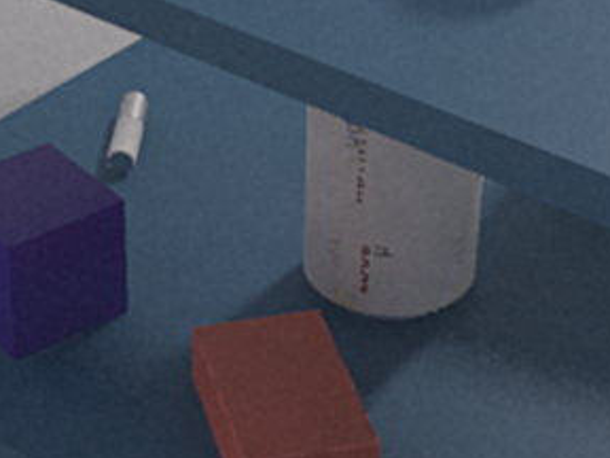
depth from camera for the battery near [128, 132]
80.5 centimetres
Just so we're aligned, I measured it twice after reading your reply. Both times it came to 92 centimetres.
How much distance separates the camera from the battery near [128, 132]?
92 centimetres
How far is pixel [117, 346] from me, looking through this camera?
81.2 centimetres
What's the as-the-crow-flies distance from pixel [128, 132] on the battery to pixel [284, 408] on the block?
21.7 centimetres
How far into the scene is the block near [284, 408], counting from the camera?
74.4 centimetres
